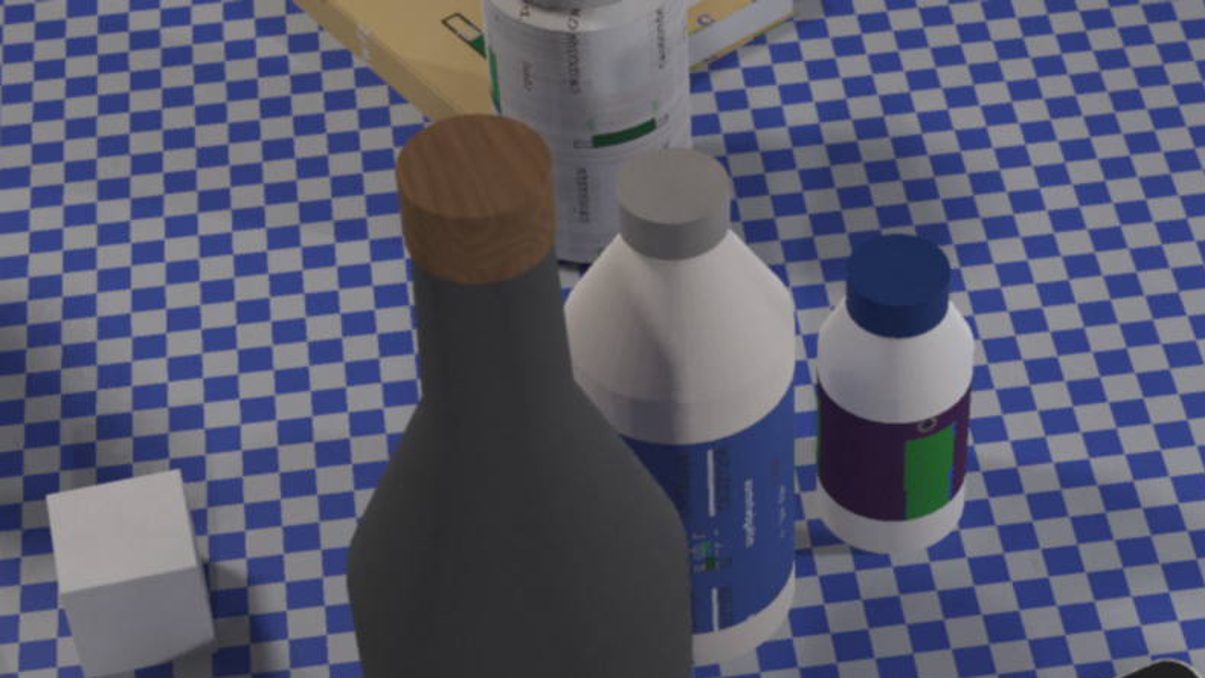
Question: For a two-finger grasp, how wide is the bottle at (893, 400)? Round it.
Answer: roughly 4 cm

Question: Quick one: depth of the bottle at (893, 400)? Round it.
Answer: roughly 83 cm

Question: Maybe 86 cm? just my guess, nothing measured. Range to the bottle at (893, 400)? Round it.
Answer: roughly 83 cm

